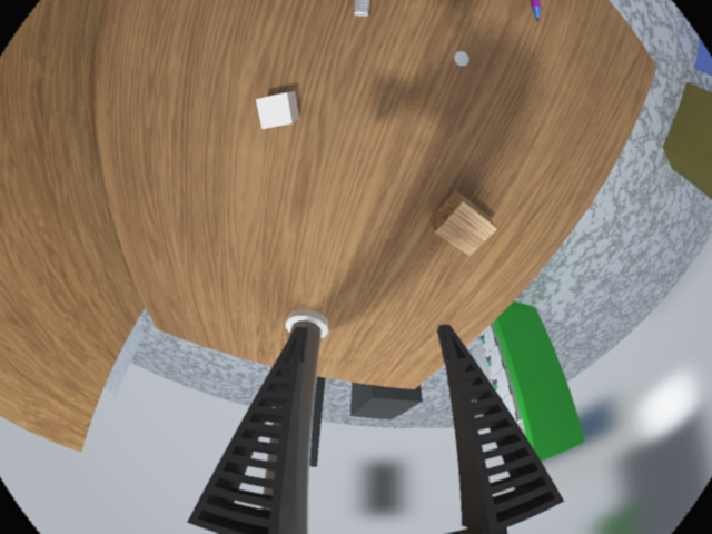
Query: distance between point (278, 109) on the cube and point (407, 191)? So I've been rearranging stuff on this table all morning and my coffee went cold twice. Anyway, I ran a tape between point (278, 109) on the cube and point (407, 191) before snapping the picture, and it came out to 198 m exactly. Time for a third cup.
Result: About 198 mm, going by the photo. Is 198 m a typo?
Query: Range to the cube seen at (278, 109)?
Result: 234 mm
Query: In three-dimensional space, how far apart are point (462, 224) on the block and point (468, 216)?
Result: 15 mm
